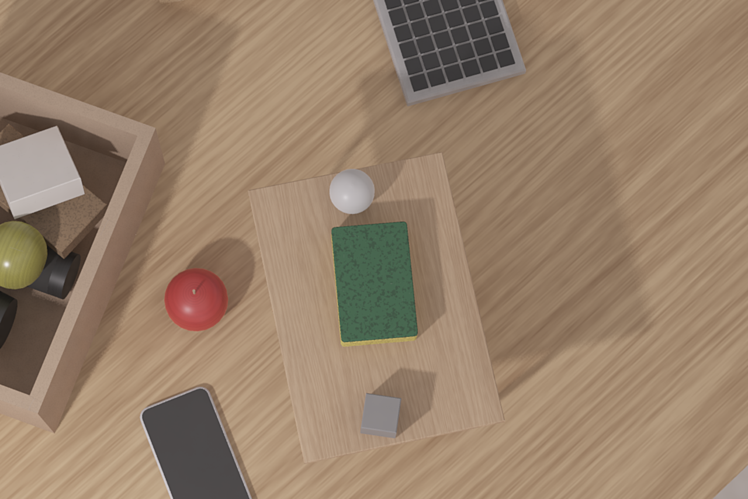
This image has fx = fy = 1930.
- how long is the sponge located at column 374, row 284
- about 0.11 m
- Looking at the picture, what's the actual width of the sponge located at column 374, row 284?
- about 0.07 m
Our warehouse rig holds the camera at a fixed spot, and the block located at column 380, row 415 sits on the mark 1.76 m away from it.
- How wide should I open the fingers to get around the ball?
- about 0.04 m
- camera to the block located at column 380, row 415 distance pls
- 1.76 m
